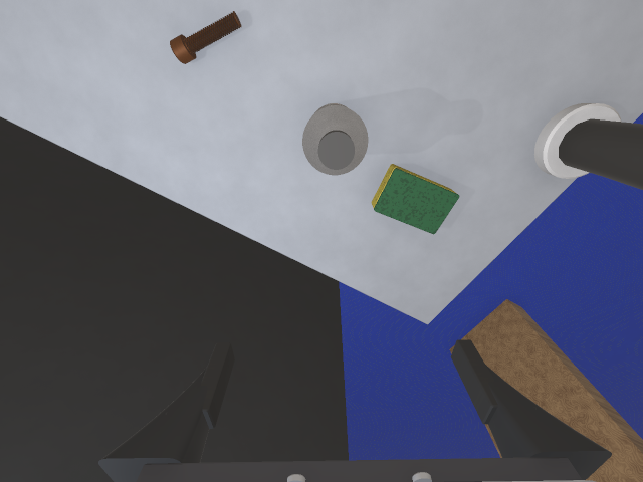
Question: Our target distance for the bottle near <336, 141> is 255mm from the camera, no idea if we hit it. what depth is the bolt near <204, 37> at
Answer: 308mm

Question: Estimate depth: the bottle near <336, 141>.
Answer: 223mm

